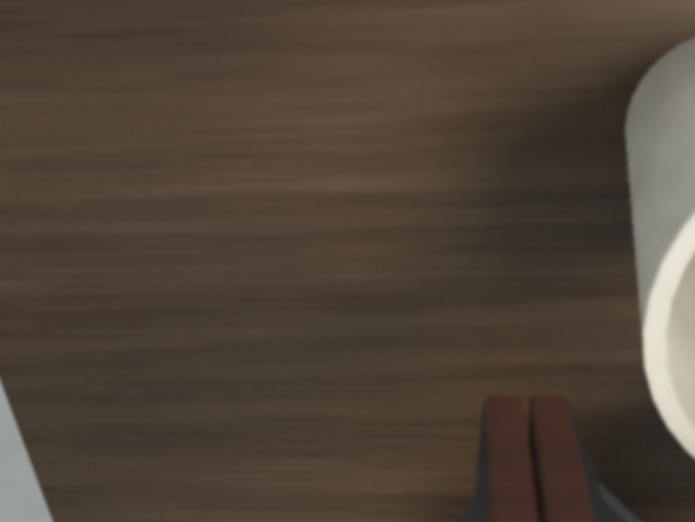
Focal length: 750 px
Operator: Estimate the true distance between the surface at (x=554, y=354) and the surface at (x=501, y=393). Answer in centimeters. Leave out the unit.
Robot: 2
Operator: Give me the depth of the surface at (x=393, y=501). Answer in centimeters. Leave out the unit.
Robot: 25
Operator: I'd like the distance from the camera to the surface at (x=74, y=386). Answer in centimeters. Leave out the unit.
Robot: 25
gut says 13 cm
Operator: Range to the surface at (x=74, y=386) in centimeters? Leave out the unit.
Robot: 25
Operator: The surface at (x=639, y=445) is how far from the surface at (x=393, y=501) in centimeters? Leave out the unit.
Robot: 8
